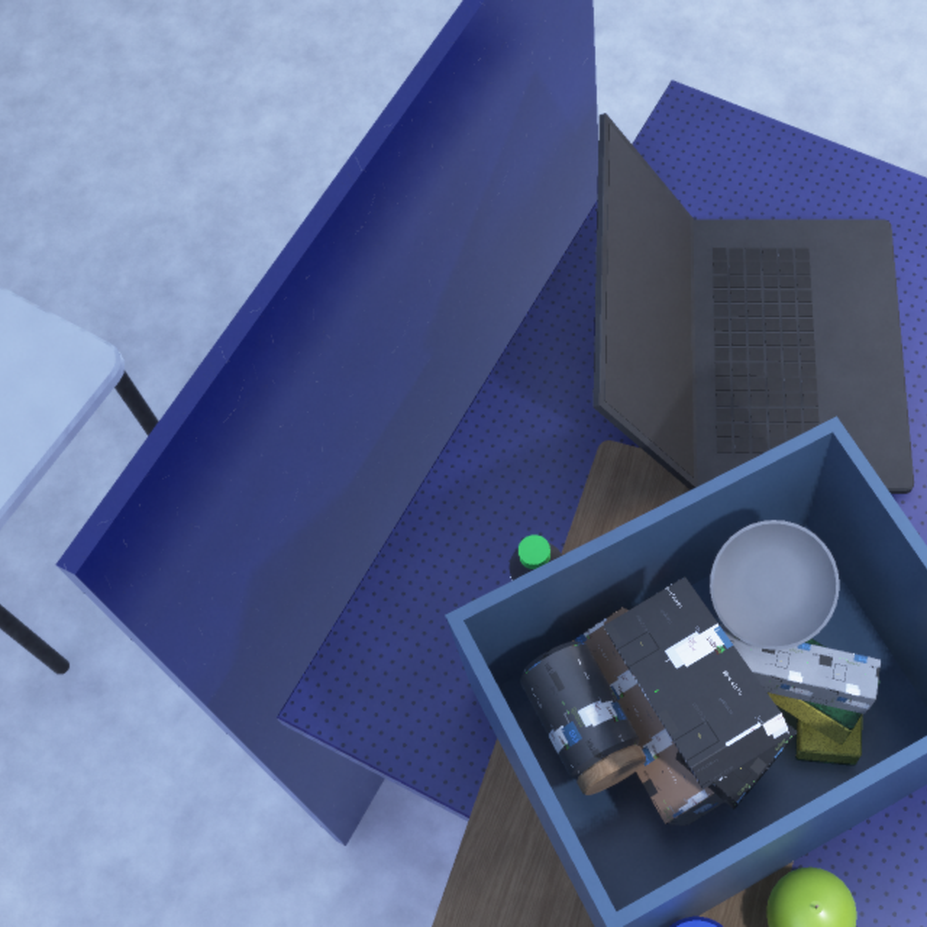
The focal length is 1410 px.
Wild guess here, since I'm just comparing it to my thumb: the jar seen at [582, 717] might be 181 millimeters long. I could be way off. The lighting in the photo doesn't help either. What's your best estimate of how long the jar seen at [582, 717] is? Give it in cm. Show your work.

Depth ≈ 126.8 cm
Edge pixels: (546, 652), (617, 781)
Apparent size = √((617 - 546)² + (781 - 652)²) = 147 px
True size = depth × apparent size / focal length = 126.8 × 147 / 1410 = 13.2 cm
